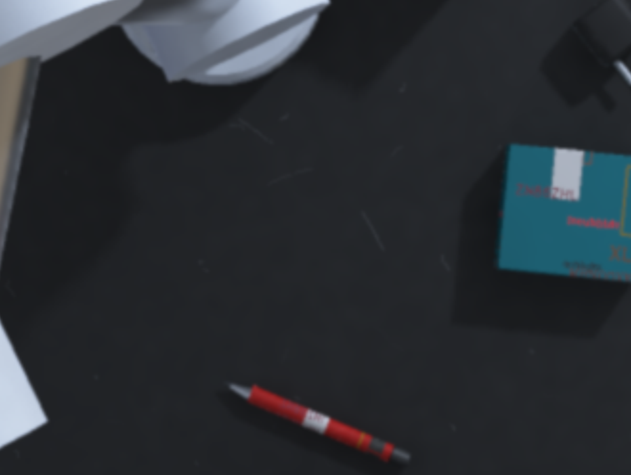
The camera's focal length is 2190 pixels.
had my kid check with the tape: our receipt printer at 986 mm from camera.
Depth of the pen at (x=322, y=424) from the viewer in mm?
1302
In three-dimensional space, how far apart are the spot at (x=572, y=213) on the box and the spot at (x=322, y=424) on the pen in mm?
194
